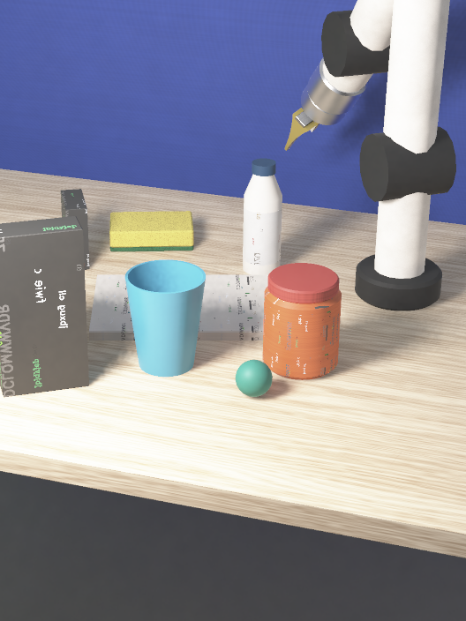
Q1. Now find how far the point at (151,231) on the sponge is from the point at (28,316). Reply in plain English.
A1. The vector from the point at (151,231) on the sponge to the point at (28,316) has a length of 0.4 metres.

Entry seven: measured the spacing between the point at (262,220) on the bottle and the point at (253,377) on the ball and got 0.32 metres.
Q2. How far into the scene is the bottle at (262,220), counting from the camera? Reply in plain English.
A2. Measured from the camera, the bottle at (262,220) is 1.66 metres away.

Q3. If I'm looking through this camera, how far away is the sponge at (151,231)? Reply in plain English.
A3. The range from the camera to the sponge at (151,231) is 1.74 metres.

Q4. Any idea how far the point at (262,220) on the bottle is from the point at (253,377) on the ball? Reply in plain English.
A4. The vector from the point at (262,220) on the bottle to the point at (253,377) on the ball has a length of 0.32 metres.

